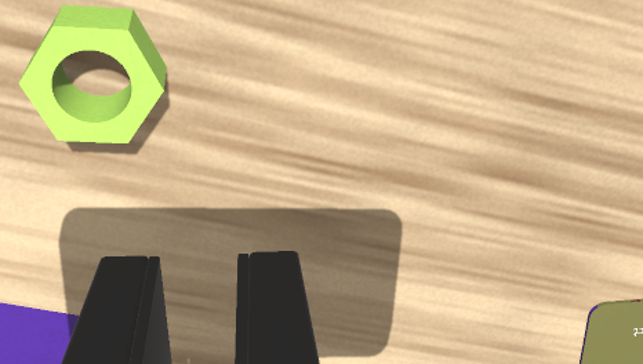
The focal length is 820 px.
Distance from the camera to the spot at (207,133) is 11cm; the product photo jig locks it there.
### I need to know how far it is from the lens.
11cm

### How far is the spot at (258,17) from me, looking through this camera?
10.3cm

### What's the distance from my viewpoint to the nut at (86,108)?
10.1cm

